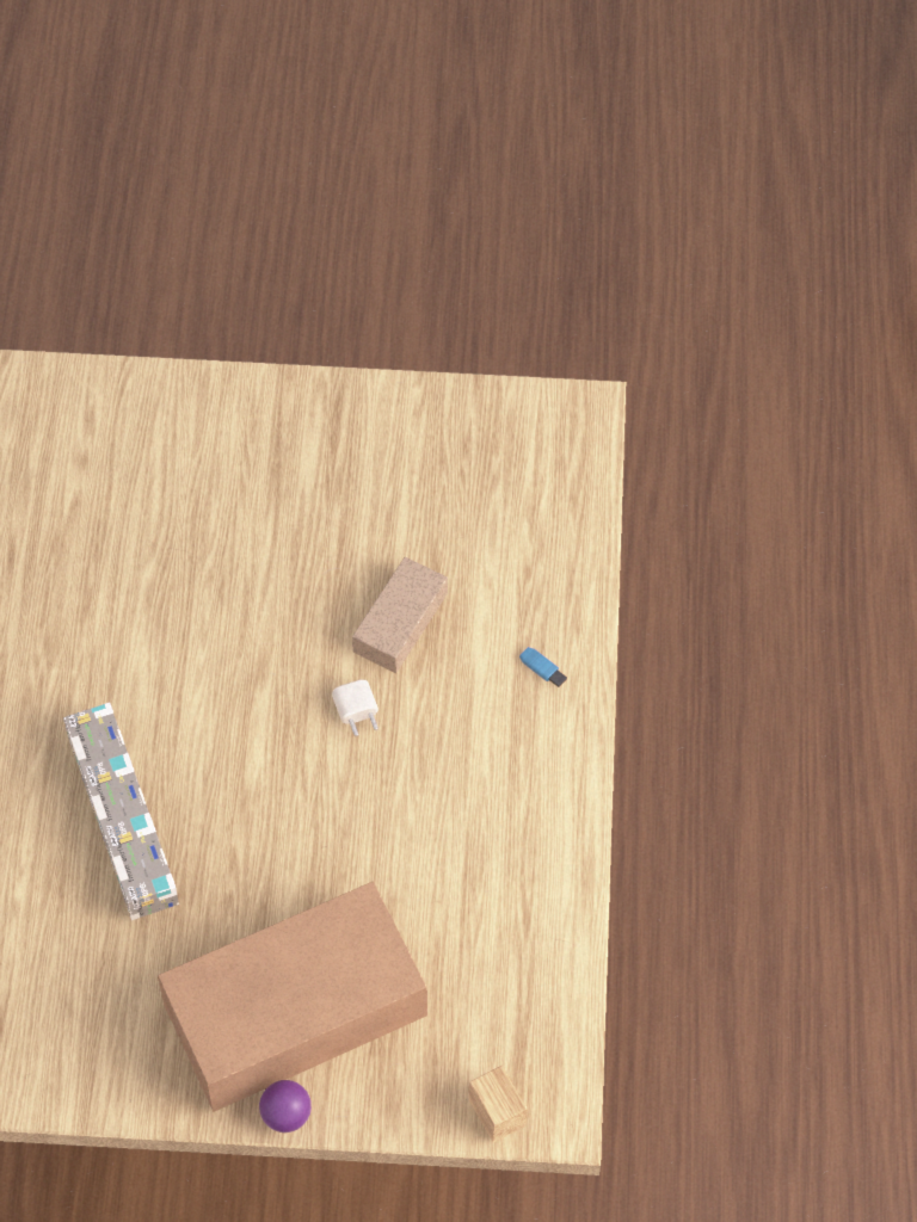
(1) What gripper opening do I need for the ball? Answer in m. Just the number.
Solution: 0.04
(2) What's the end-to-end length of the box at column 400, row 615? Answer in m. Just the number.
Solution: 0.1
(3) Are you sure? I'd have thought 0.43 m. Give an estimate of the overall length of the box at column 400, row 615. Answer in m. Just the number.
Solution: 0.1
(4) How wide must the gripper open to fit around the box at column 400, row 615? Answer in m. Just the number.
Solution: 0.05
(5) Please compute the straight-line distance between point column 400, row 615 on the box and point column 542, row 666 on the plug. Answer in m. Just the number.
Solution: 0.14
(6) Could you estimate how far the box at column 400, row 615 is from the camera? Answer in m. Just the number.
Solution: 2.56
